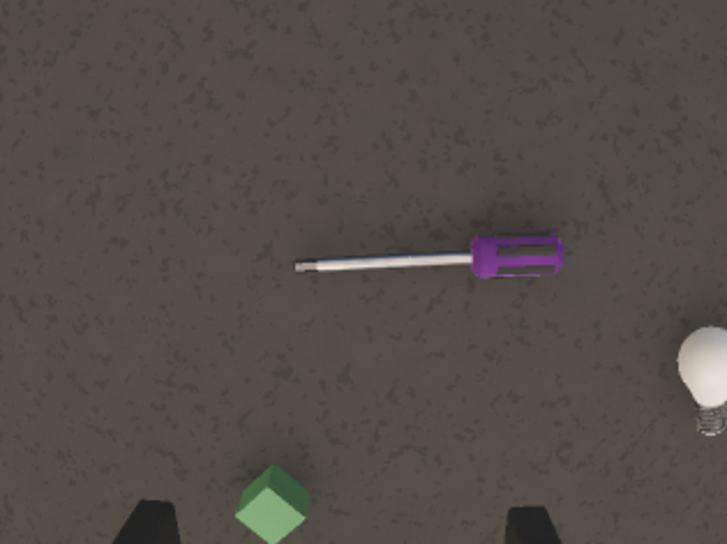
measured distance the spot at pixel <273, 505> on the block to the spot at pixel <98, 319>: 4.9 inches
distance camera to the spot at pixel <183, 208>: 10.5 inches
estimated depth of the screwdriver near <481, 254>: 9.9 inches
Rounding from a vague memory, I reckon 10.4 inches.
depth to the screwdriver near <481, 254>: 9.9 inches
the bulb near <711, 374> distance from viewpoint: 9.8 inches
